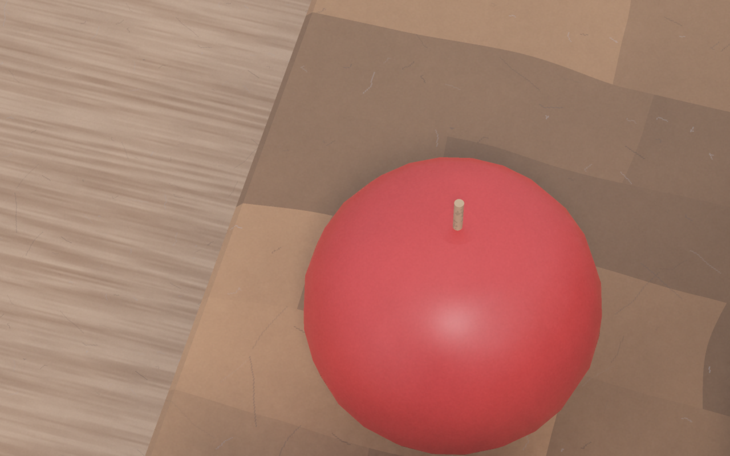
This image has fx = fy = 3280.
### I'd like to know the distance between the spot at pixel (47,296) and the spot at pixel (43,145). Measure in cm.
about 10.1 centimetres

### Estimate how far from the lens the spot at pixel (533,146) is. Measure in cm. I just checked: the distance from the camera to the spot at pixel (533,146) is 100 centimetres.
100 centimetres

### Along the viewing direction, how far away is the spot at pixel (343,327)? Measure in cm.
about 89.1 centimetres

